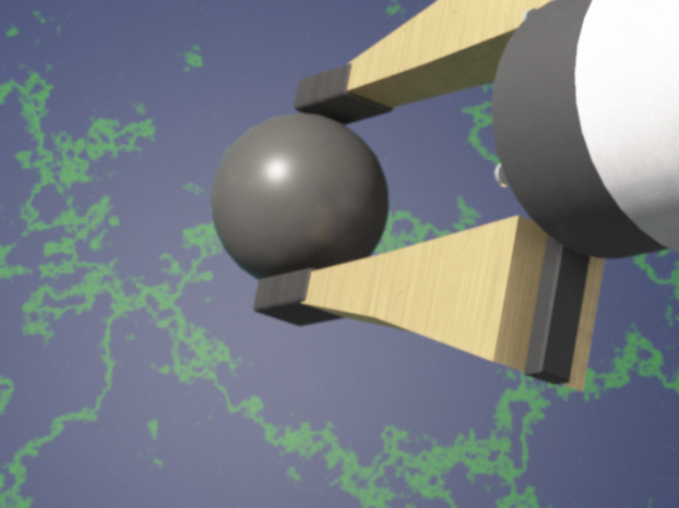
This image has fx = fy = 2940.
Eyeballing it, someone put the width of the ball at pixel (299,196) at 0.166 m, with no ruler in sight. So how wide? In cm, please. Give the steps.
Distance from the camera ≈ 70.0 cm
Opposite edges: (211, 207), (385, 178)
Size in pixels = √((385 − 211)² + (207 − 178)²) = 176 px
Actual size = distance from the camera × size in pixels ÷ focal length = 70.0 × 176 ÷ 2940 = 4.2 cm
